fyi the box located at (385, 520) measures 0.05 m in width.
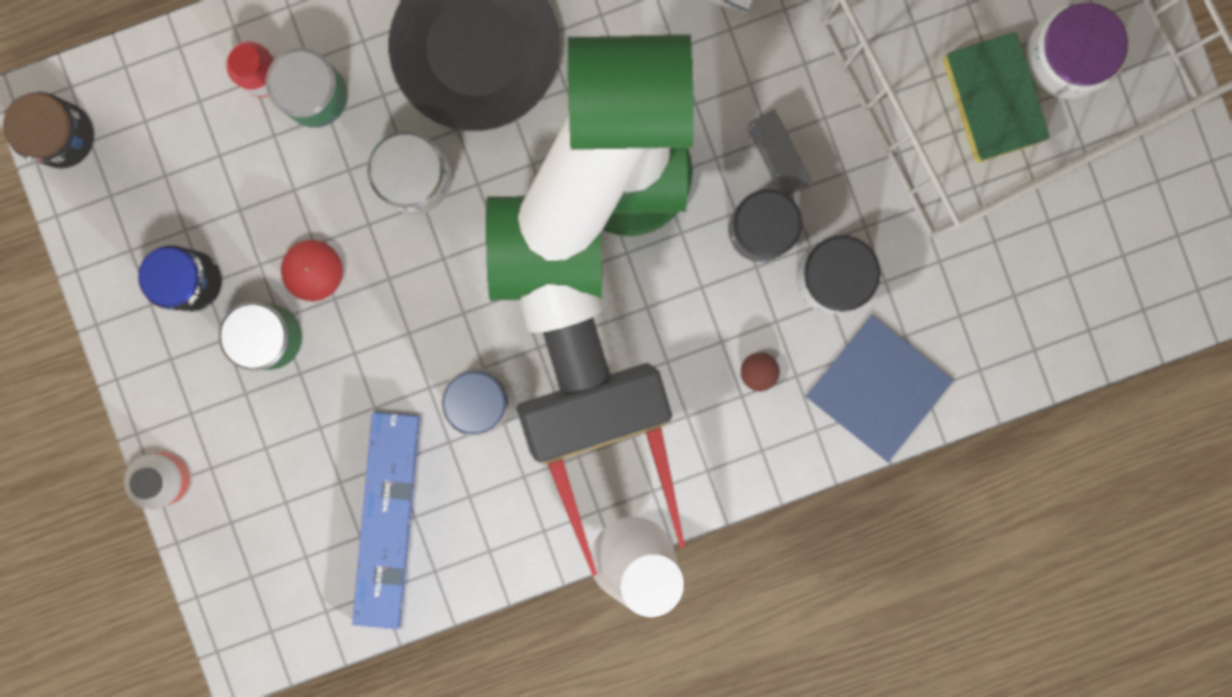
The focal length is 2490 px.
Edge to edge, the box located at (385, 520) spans 0.05 m.
